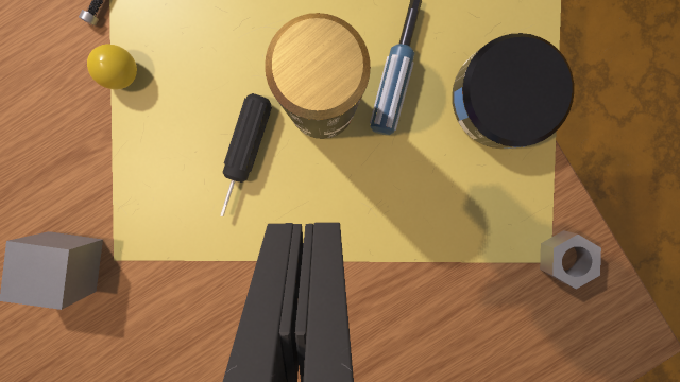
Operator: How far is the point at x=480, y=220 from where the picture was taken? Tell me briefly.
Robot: Estimated at 34.3 centimetres.
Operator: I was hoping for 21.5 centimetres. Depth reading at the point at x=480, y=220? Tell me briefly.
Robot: Estimated at 34.3 centimetres.
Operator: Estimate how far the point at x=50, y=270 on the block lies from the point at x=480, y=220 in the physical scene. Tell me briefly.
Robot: 33.1 centimetres or so.
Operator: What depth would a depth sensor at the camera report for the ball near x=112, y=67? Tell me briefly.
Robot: The ball near x=112, y=67 sits about 29.8 centimetres away.
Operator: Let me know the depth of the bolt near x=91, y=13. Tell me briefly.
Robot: Depth: 31.9 centimetres.
